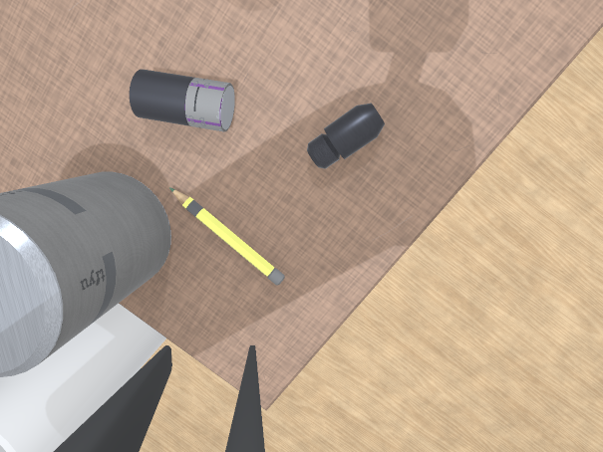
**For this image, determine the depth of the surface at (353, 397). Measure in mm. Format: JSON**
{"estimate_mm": 1209}

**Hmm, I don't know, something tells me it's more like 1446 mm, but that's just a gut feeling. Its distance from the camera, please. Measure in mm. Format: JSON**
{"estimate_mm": 1209}

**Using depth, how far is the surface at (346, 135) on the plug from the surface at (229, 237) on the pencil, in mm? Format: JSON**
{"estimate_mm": 92}

